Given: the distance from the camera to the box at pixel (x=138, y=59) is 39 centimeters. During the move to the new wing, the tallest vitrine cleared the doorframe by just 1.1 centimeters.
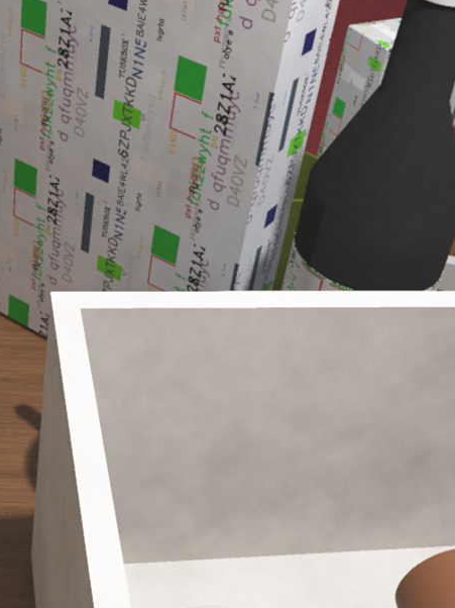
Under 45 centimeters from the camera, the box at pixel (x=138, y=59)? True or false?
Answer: true
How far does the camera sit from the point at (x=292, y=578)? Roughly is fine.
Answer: about 40 centimeters
